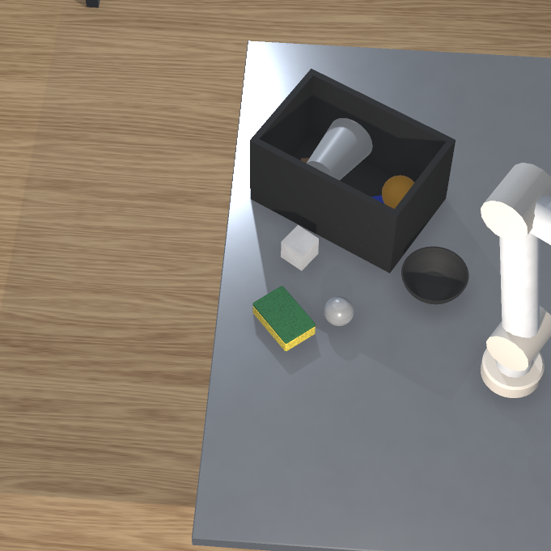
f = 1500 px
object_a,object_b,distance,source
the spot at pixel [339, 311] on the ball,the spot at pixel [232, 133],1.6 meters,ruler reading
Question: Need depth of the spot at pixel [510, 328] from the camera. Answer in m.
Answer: 2.75

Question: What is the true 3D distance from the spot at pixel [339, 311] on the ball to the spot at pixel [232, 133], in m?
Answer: 1.6

